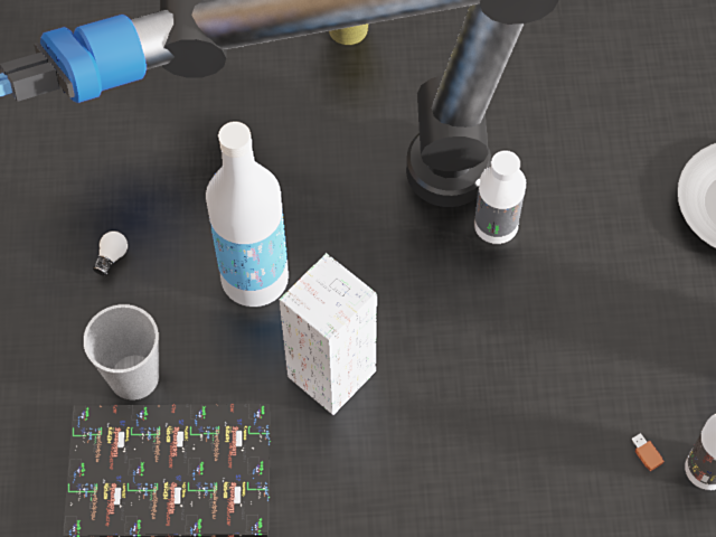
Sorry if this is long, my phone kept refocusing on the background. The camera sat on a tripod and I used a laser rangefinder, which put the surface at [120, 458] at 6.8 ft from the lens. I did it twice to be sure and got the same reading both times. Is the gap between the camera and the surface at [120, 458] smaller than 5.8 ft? no
